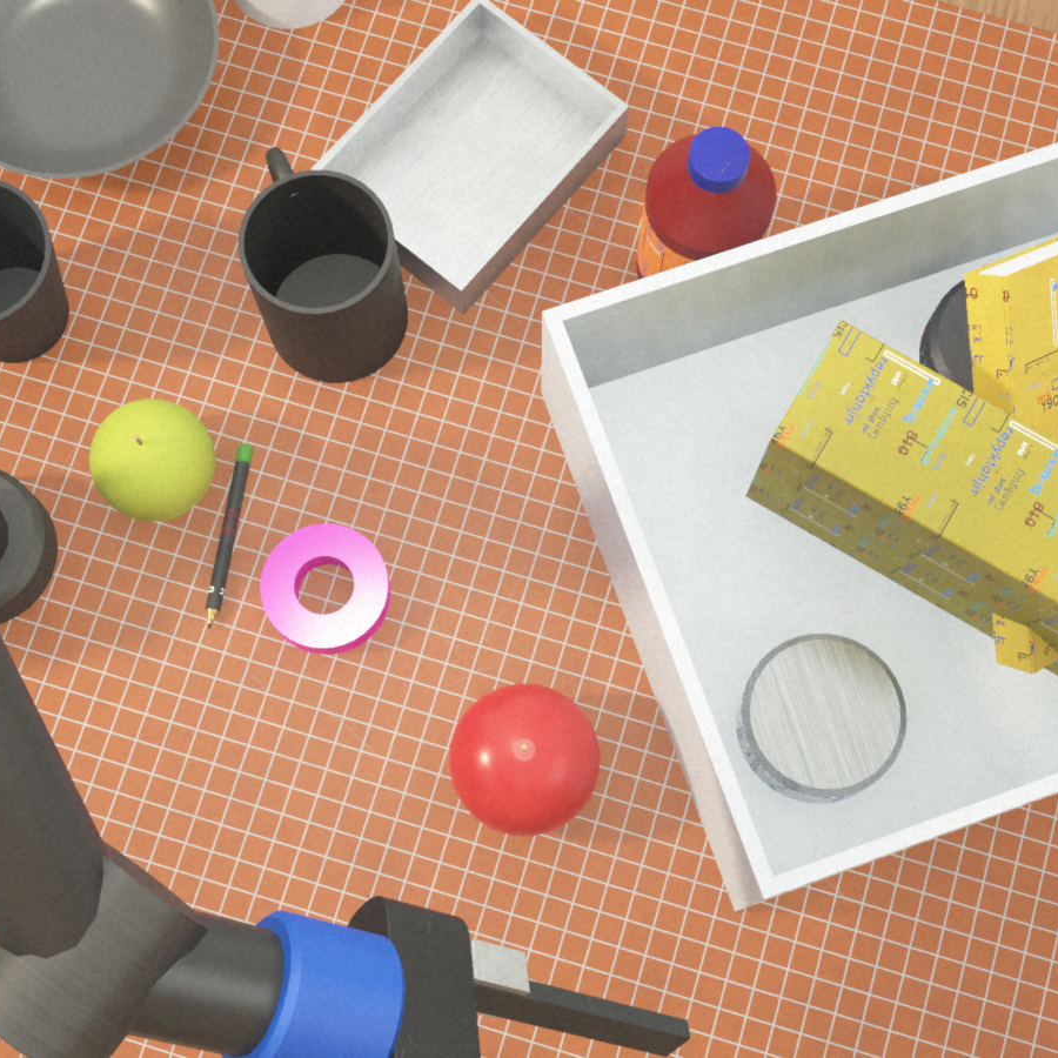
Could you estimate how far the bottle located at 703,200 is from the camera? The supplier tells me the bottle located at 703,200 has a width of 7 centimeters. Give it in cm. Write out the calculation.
Actual span = 7.0 cm (from the question)
Edge pixels: (643, 214), (771, 172)
Span in the image = √((771 − 643)² + (214 − 172)²) = 135 px
Focal length ≈ 1770 px
Distance = focal length × actual span / span in the image = 1770 × 7.0 / 135 = 91.8 cm
